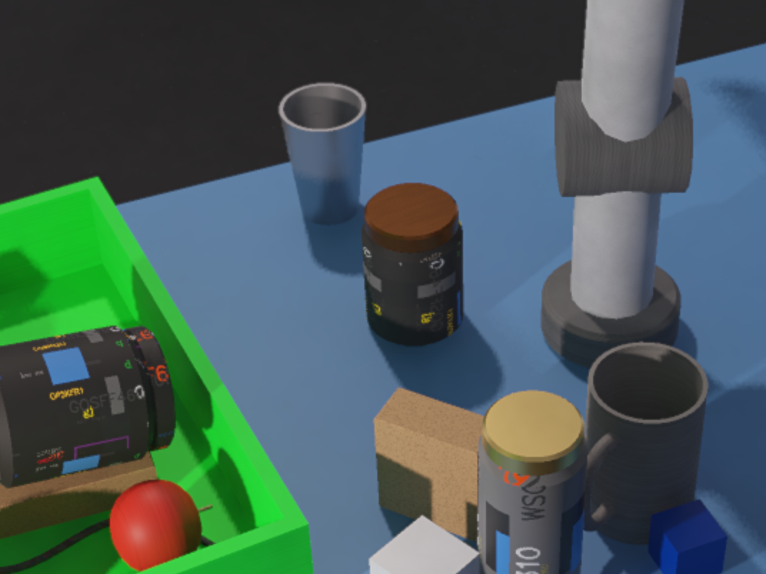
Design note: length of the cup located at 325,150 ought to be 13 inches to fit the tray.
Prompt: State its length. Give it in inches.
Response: 4.4 inches.

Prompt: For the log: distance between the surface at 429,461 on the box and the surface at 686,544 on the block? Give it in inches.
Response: 6.7 inches.

